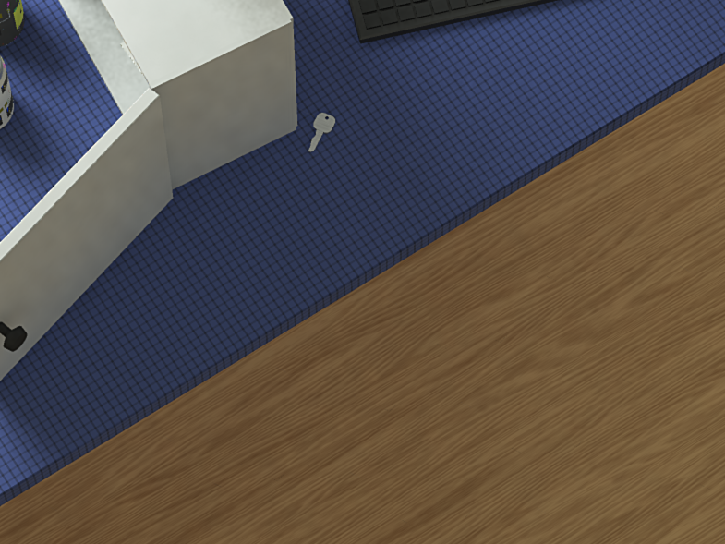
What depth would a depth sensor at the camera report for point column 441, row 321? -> approximately 417 centimetres
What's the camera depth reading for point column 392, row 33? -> approximately 356 centimetres
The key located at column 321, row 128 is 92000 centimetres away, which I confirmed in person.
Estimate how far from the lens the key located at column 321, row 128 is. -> About 353 centimetres, going by the photo. Is 92000 centimetres a typo?
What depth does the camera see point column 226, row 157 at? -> approximately 350 centimetres
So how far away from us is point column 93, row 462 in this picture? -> approximately 410 centimetres
